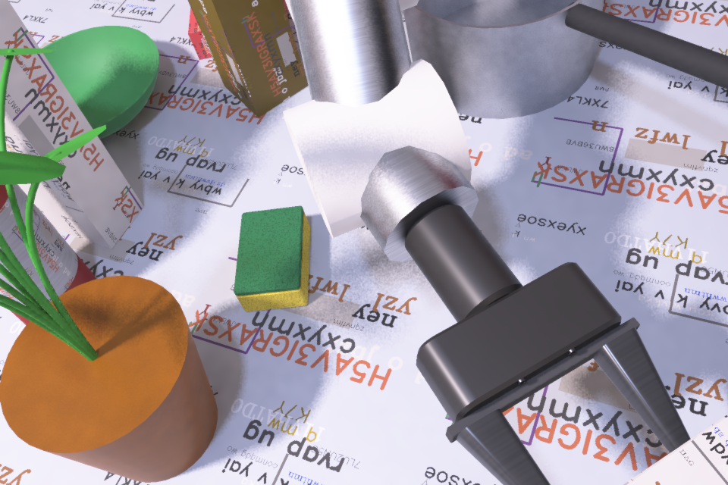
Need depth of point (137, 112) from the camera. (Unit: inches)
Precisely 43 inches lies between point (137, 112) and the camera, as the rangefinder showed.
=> 43
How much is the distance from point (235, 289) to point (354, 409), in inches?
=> 7.9
